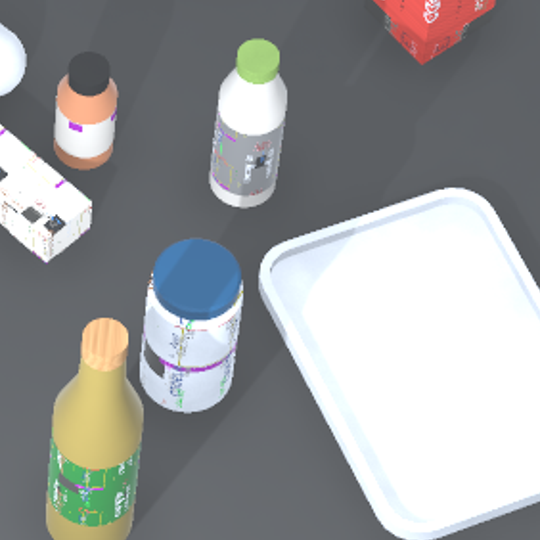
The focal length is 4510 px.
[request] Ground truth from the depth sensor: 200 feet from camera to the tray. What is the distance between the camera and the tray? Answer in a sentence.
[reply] I think there's been a mix-up: it looks like 10.5 feet, not 200 feet.
